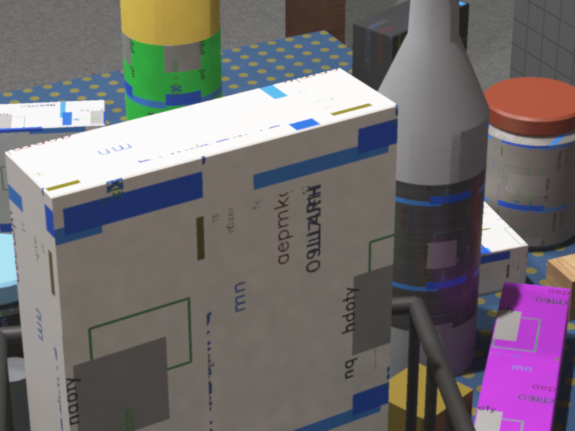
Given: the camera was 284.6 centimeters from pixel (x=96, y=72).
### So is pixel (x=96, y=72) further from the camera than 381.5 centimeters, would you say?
No.

